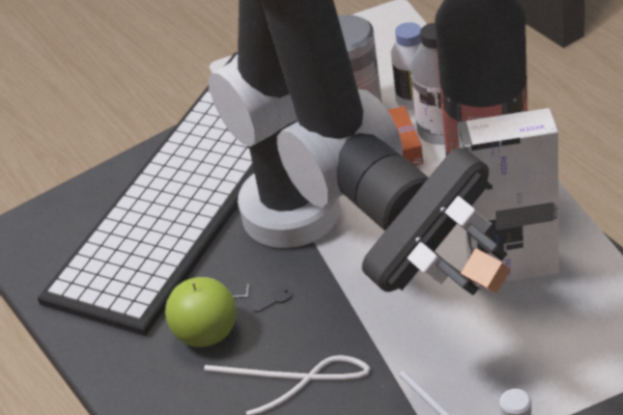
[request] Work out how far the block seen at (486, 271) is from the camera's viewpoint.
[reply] Around 114.3 cm.
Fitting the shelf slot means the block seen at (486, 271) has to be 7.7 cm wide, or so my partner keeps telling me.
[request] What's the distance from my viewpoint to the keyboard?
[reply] Around 146 cm.
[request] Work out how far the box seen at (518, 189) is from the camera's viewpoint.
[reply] About 129.1 cm.
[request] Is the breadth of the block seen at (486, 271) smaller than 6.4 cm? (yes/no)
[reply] yes
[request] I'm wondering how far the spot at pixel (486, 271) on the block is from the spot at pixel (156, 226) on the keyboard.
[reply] 45.6 cm
